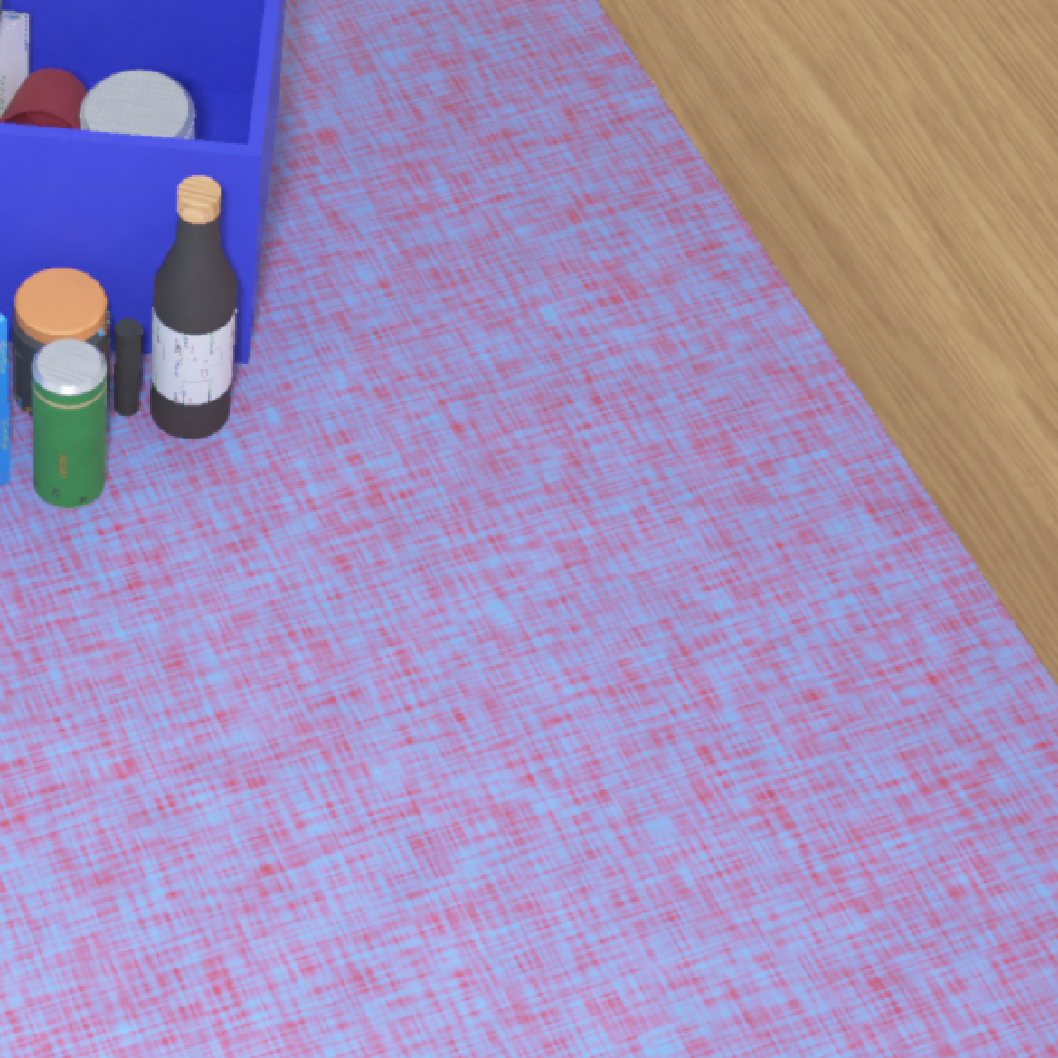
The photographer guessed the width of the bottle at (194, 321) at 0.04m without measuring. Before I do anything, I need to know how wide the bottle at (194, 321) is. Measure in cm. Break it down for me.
Distance ≈ 239.2 cm
Edges: (154, 305), (234, 309)
Apparent size = √((234 - 154)² + (309 - 305)²) = 80 px
Focal length ≈ 3350 px
Actual size = distance · apparent size / focal length = 239.2 · 80 / 3350 = 5.7 cm
